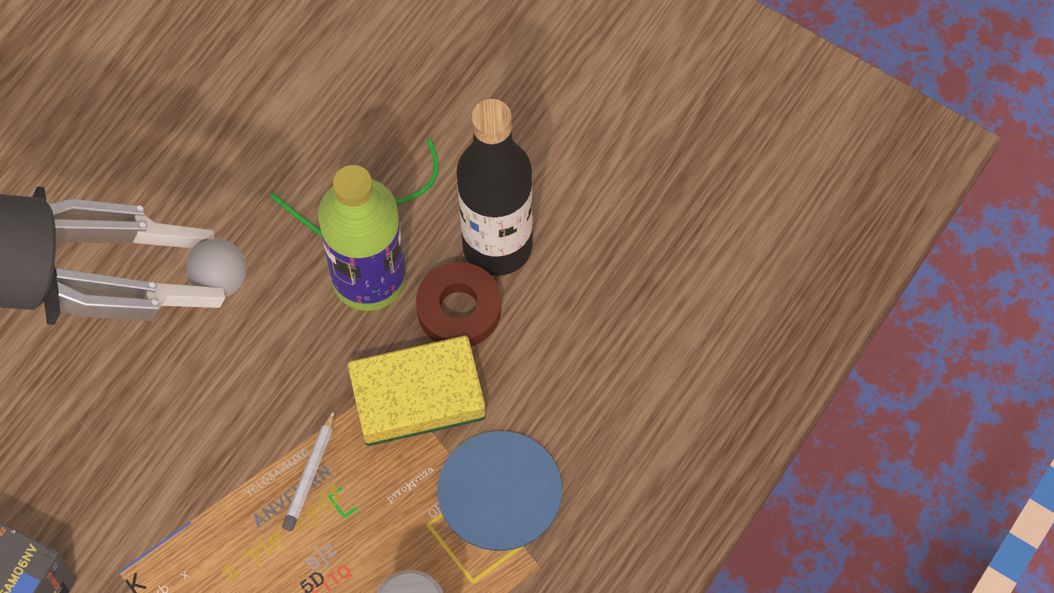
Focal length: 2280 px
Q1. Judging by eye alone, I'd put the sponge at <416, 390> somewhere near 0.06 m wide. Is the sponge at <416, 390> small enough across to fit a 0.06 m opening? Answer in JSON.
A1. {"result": false}

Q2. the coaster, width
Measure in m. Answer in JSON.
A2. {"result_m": 0.1}

